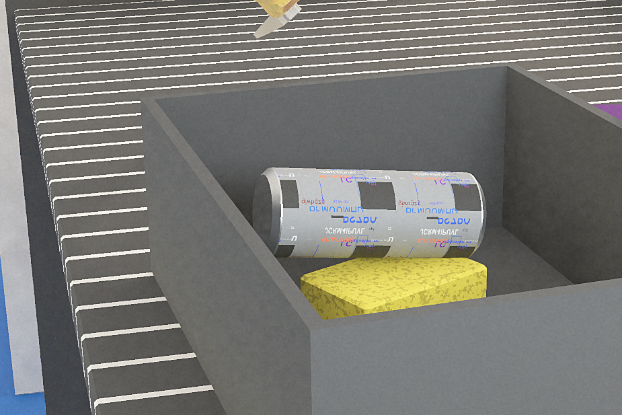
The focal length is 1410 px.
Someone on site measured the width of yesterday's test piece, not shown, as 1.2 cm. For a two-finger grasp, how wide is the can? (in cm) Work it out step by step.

Depth ≈ 83.8 cm
Edges: (368, 258), (369, 170)
Size in the image = sqrt((369 - 368)^2 + (258 - 170)^2) = 88 px
Real size = depth * size in the image / focal length = 83.8 * 88 / 1410 = 5.2 cm
